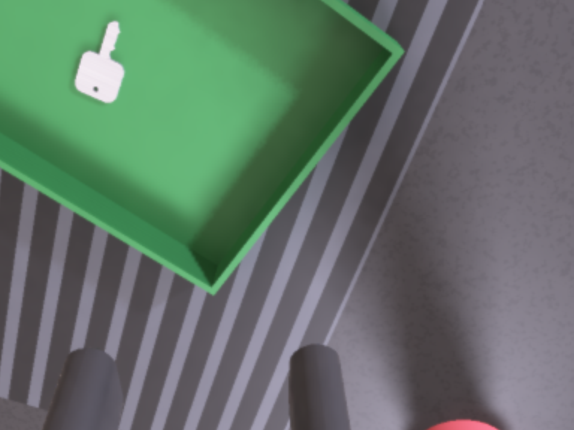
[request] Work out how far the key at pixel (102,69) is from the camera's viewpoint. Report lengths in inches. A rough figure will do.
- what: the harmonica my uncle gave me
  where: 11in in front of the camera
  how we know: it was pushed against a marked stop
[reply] 15in
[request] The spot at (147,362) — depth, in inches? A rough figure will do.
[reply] 19in
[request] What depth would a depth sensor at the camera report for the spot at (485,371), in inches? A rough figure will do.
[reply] 19in
